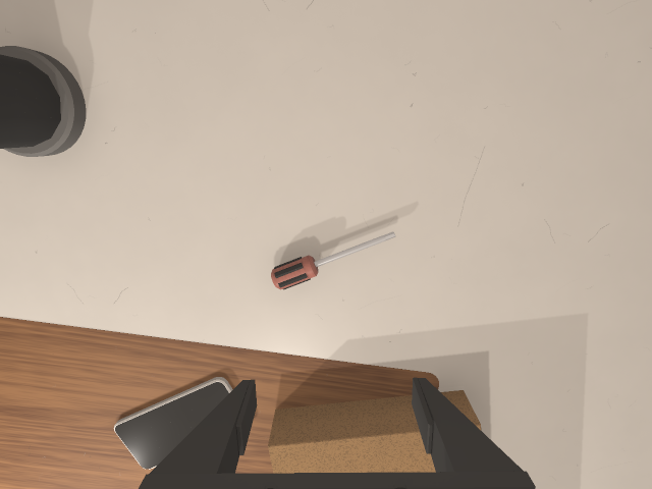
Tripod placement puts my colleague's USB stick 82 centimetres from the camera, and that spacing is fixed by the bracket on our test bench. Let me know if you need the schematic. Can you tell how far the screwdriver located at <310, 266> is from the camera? 37.7 centimetres
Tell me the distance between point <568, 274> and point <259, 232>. 30.6 centimetres
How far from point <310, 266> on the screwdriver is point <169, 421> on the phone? 24.1 centimetres
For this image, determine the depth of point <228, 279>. 40.5 centimetres
